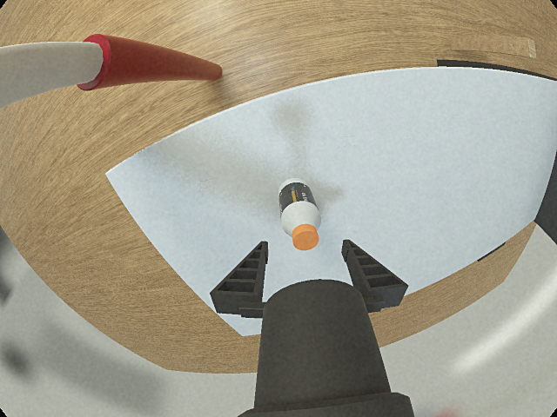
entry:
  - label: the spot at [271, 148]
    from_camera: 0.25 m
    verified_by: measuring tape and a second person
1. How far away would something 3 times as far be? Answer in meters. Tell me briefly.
That comes to 0.75 m.
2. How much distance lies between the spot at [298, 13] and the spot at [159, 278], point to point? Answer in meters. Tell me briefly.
It comes to 1.917 m.
